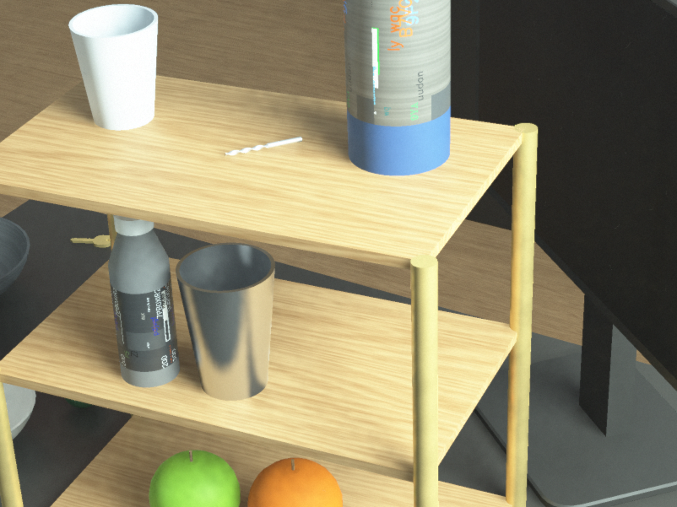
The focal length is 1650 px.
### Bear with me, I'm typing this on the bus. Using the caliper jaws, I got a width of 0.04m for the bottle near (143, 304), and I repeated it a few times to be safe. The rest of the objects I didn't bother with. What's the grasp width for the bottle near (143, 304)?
0.04m

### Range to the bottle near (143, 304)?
1.1m

